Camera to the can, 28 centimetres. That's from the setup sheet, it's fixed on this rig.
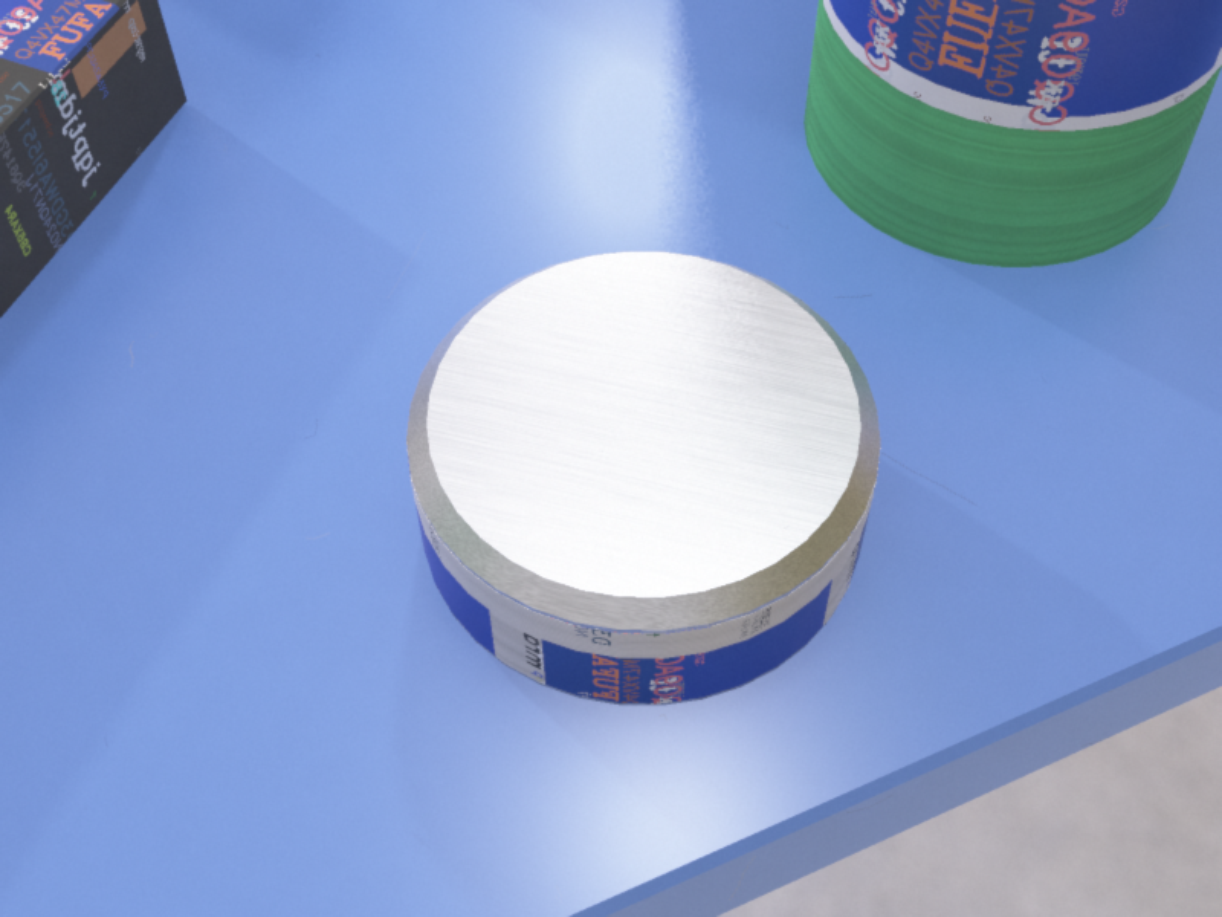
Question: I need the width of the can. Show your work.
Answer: Distance from the camera = 28.0 cm (your figure)
Endpoints: (407, 447), (869, 508)
Apparent size = √((869 − 407)² + (508 − 447)²) = 466 px
Focal length ≈ 1570 px
True size = distance from the camera × apparent size ÷ focal length = 28.0 × 466 ÷ 1570 = 8.3 cm
